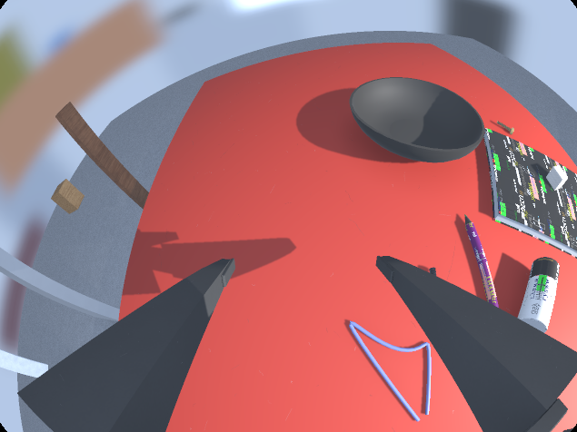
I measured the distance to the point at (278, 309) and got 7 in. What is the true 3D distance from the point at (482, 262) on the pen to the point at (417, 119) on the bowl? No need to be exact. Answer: 9 in
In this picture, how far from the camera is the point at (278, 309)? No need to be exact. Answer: 7 in
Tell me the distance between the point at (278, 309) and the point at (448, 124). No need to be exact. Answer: 13 in
